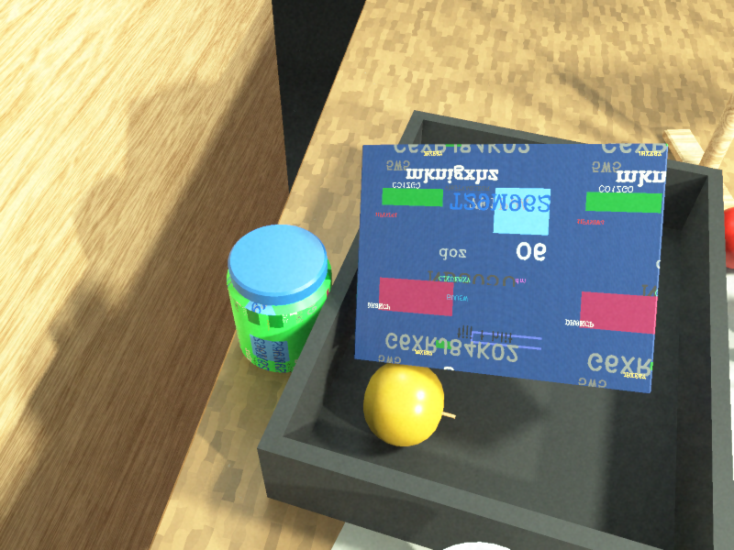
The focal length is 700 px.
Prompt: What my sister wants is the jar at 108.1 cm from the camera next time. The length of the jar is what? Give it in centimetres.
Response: 11.5

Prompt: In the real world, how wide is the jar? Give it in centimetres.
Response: 7.5

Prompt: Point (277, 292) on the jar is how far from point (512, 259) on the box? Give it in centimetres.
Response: 17.1

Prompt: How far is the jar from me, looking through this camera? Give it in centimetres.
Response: 51.8

